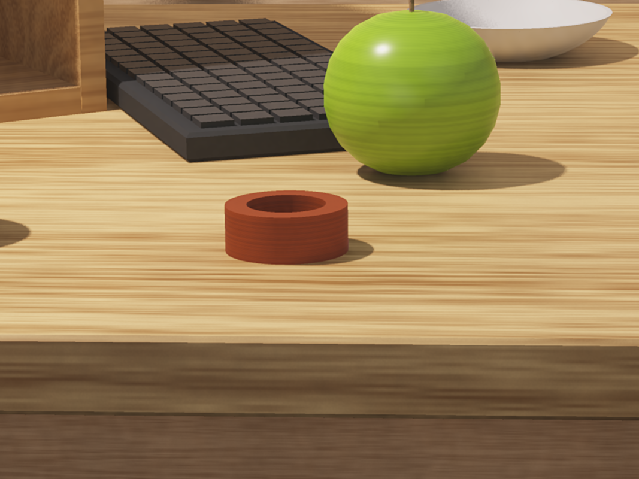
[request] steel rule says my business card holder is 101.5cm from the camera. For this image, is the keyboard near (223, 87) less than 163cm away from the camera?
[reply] yes
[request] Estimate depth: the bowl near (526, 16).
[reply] around 161.6cm
